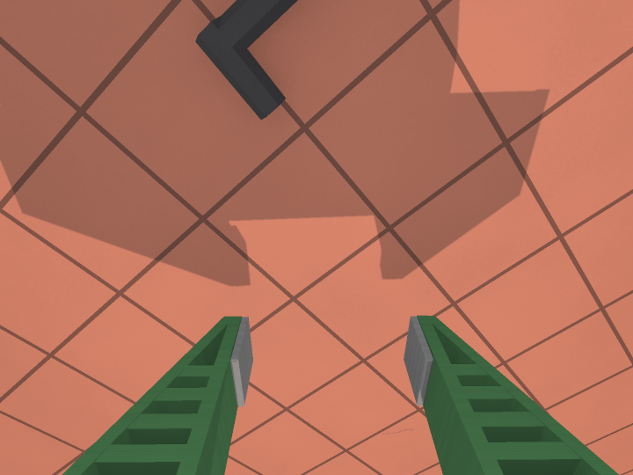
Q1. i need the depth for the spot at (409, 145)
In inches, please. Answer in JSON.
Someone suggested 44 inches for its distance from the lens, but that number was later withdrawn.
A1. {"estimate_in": 3.7}

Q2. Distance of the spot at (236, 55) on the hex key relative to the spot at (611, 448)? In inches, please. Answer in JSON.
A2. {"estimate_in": 8.8}

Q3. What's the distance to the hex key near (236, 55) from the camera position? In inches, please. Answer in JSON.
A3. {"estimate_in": 3}

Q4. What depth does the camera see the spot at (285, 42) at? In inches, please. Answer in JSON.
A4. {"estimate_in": 3.2}

